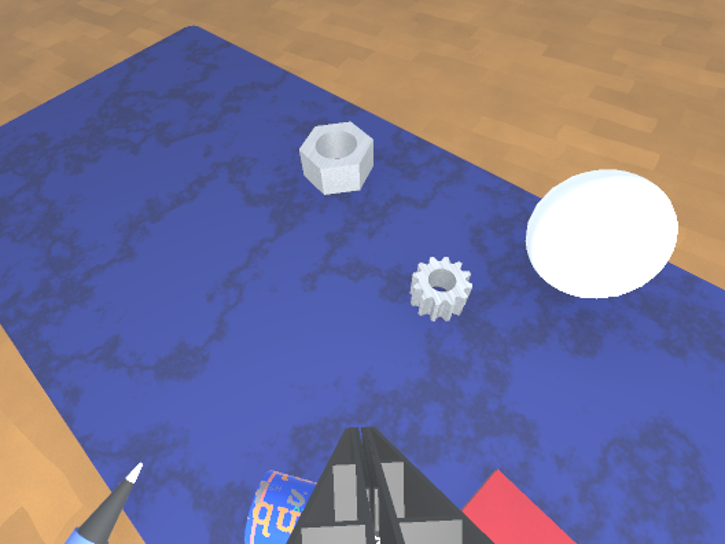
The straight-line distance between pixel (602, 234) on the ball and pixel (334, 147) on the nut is 0.16 m.
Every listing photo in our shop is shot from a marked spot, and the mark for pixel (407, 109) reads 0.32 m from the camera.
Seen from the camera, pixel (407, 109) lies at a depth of 0.32 m.
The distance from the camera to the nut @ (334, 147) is 0.282 m.
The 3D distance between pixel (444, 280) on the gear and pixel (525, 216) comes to 0.075 m.
